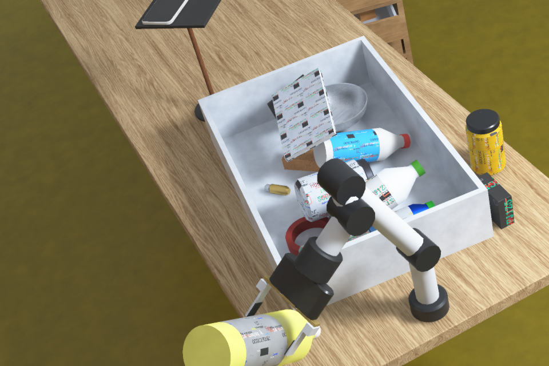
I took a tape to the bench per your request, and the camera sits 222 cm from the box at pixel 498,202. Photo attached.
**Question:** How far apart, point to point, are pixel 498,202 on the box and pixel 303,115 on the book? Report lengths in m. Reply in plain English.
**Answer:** The Euclidean distance from pixel 498,202 on the box to pixel 303,115 on the book measures 0.54 m.

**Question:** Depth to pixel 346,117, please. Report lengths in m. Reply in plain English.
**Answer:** The depth of pixel 346,117 is 2.69 m.

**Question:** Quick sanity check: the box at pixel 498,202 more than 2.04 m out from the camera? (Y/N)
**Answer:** Y

